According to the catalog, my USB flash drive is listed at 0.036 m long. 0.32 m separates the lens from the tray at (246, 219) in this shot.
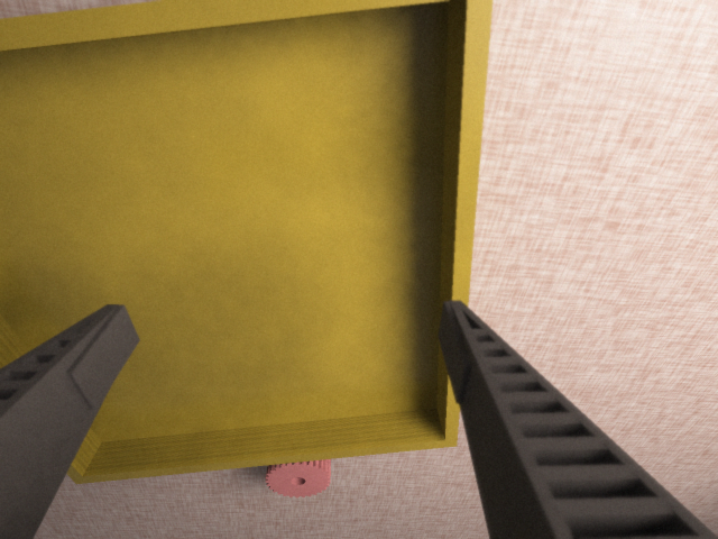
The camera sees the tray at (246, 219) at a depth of 0.32 m.
